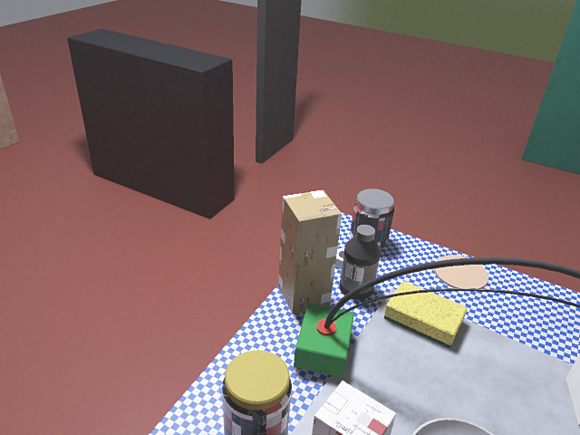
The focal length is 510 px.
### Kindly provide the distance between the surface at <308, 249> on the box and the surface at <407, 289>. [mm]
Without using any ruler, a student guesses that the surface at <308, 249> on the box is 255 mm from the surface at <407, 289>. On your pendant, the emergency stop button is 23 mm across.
201

